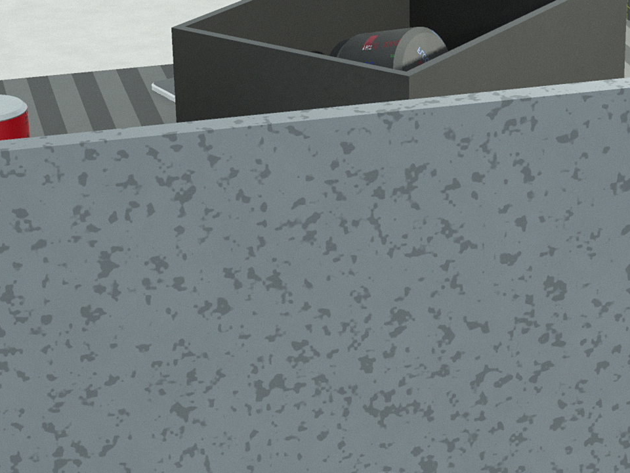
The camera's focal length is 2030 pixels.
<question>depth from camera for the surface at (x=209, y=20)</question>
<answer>1.86 m</answer>
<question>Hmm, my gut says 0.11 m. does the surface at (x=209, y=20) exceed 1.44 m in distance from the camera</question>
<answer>yes</answer>
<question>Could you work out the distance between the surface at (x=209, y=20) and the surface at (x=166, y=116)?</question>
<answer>0.42 m</answer>
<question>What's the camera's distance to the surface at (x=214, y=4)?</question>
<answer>4.82 m</answer>
